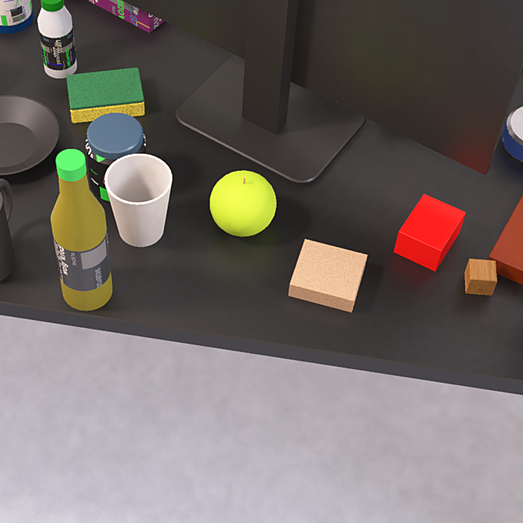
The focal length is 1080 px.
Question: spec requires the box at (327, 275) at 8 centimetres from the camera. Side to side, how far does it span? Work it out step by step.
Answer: Distance: about 127.2 cm
Edge pixels: (295, 266), (359, 283)
Span in the image = sqrt((359 - 295)^2 + (283 - 266)^2) = 66 px
Physical span = distance * span in the image / focal length = 127.2 * 66 / 1080 = 7.8 cm
